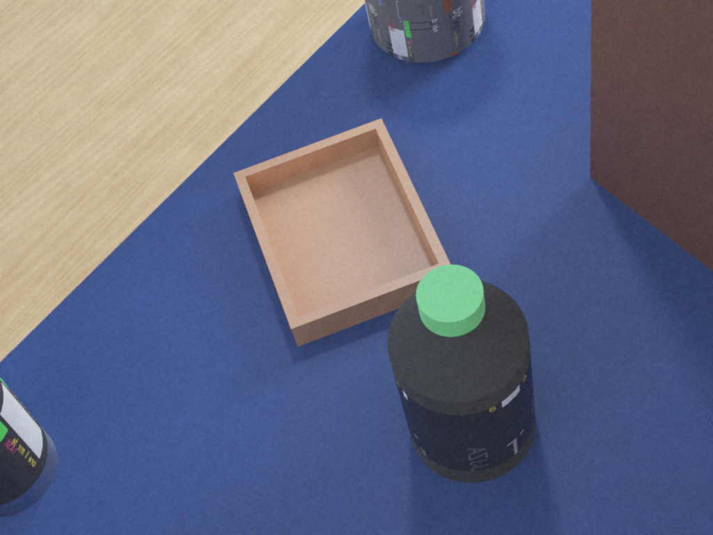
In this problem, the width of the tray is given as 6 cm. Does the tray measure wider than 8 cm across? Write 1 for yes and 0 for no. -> 0
